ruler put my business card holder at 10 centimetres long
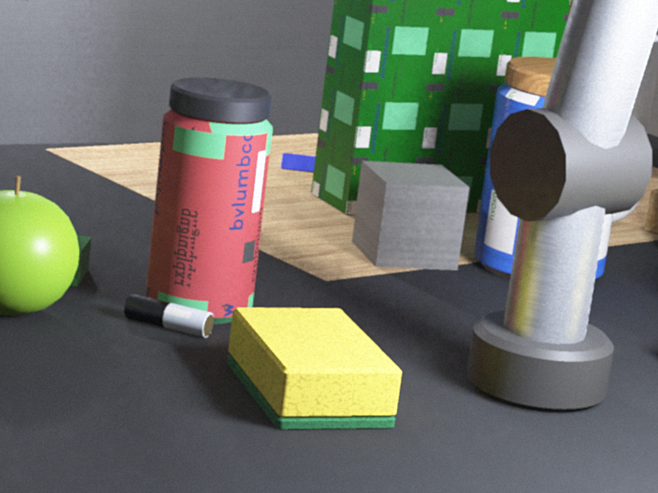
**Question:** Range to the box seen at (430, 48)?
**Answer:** ~136.6 centimetres

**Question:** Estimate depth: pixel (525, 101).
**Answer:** ~123.2 centimetres

